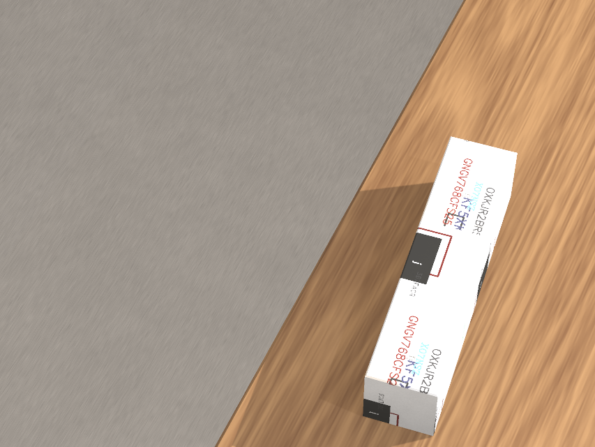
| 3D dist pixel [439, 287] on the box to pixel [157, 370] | 114.3 cm |
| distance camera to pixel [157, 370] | 207.6 cm |
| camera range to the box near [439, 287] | 96.9 cm |
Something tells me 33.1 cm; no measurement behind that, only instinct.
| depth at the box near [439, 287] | 96.9 cm |
